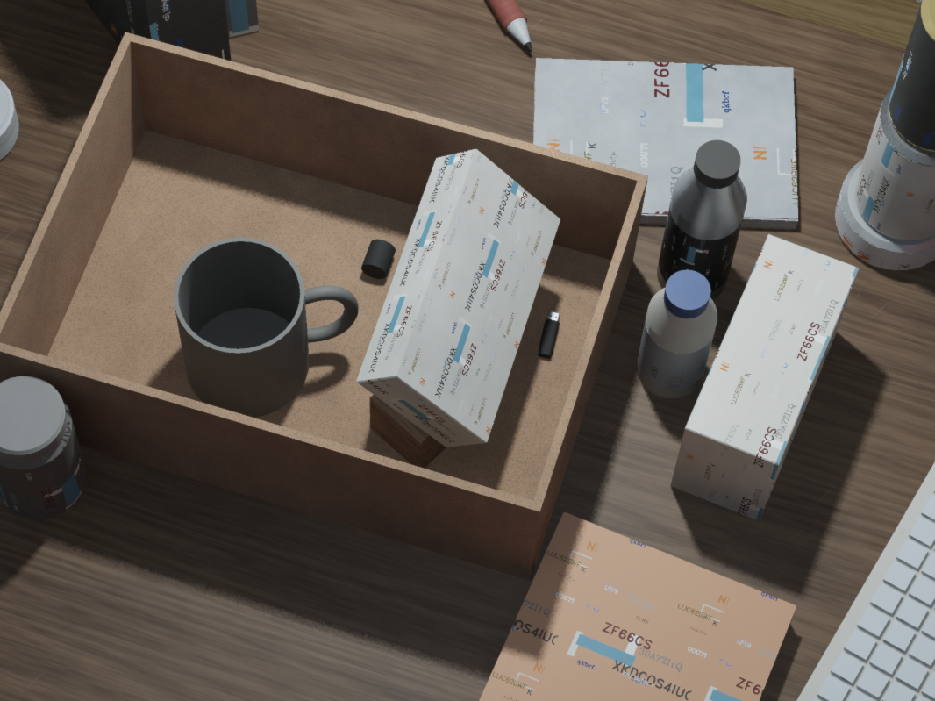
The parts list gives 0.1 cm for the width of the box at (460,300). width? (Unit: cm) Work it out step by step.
0.1 cm can't be right, so I'll go by the picture.
Distance from the camera ≈ 164.7 cm
Edge pixels: (395, 274), (526, 321)
Span in the image = √((526 − 395)² + (321 − 274)²) = 139 px
Focal length ≈ 2450 px
True span = distance from the camera × span in the image ÷ focal length = 164.7 × 139 ÷ 2450 = 9.3 cm
